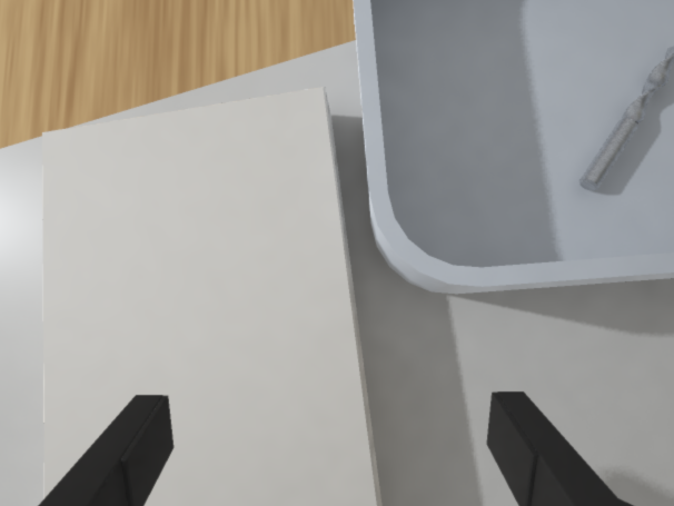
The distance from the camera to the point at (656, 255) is 135 millimetres.
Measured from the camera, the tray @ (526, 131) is 188 millimetres away.
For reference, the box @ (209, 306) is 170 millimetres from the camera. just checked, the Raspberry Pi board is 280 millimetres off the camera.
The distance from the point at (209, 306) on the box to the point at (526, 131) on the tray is 161 millimetres.
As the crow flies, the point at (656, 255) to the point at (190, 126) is 184 millimetres.
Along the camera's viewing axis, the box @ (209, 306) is 170 millimetres out.
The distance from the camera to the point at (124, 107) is 219 millimetres.
